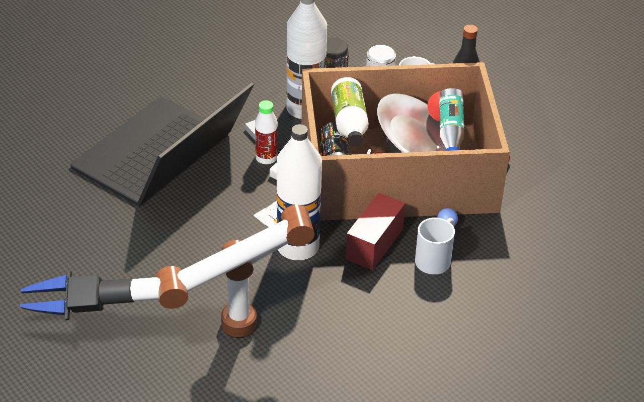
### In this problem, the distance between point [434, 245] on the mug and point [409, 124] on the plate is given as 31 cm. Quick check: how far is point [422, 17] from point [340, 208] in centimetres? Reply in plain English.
The vector from point [422, 17] to point [340, 208] has a length of 67 cm.

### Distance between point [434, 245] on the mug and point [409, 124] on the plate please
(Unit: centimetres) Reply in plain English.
As the crow flies, point [434, 245] on the mug to point [409, 124] on the plate is 31 cm.

